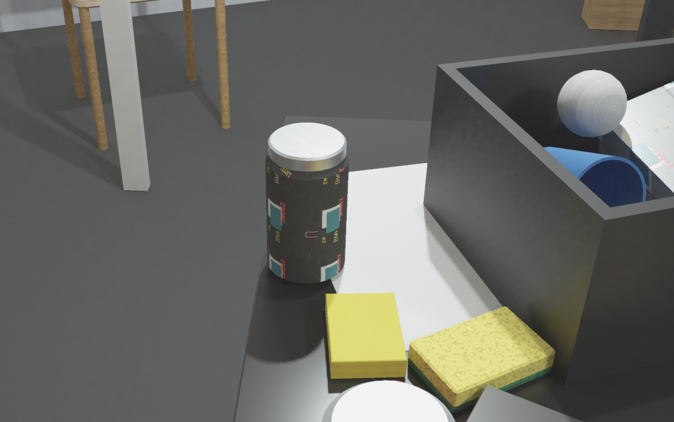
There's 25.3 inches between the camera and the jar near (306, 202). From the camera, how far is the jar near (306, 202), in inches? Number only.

25.3

